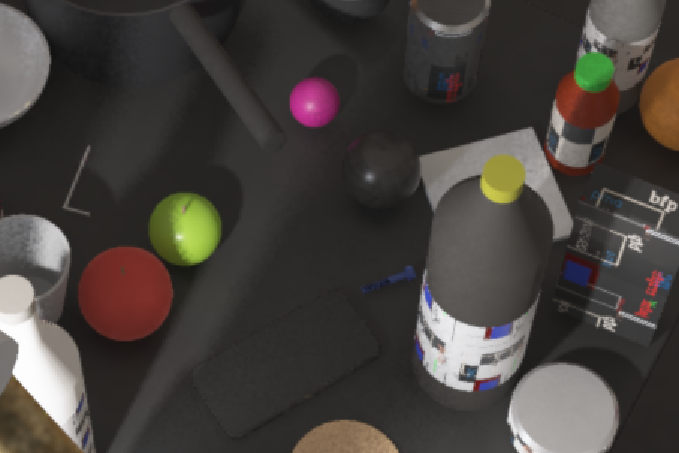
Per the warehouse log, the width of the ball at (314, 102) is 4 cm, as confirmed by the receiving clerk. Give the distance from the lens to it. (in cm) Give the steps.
Physical span ≈ 4.0 cm (from the question)
Edge pixels: (290, 102), (338, 102)
Apparent span = 338 − 290 = 48 px
Focal length ≈ 2150 px
Distance from the camera = focal length × physical span ÷ apparent span = 2150 × 4.0 ÷ 48 = 179.2 cm
